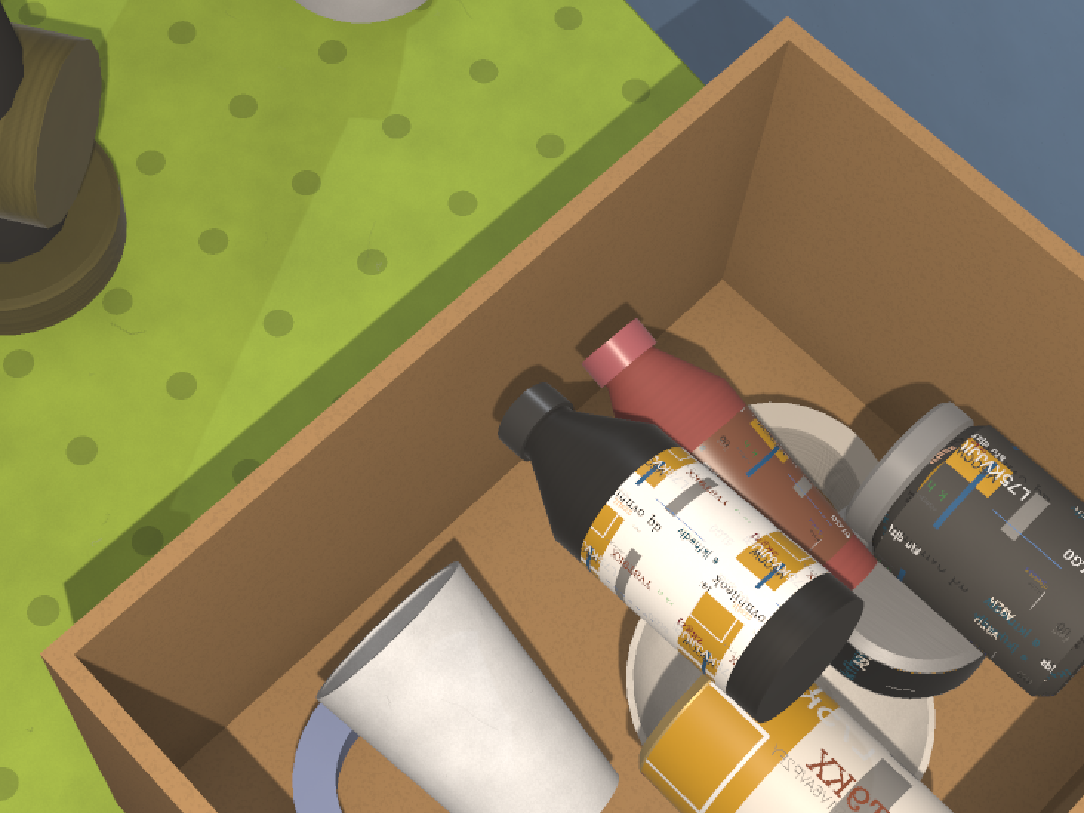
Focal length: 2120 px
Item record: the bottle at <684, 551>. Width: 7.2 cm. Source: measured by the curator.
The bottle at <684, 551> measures 7.2 cm across.
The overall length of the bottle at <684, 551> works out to 19.4 cm.
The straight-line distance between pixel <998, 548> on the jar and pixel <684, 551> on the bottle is 16.9 cm.
